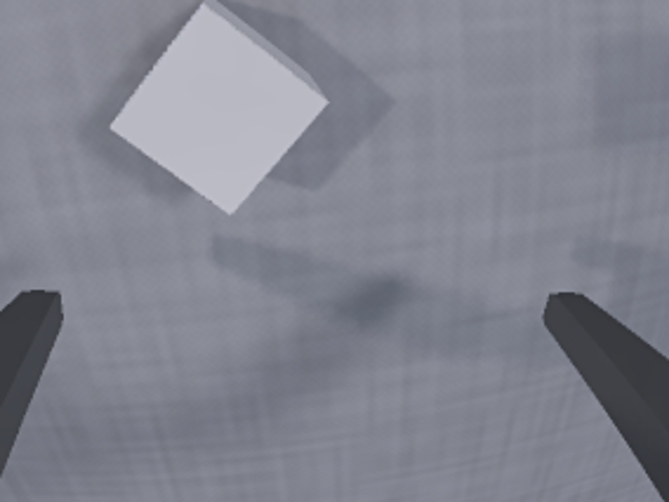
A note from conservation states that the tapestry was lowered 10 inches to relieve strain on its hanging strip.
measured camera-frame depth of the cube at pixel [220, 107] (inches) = 4
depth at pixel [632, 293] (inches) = 7
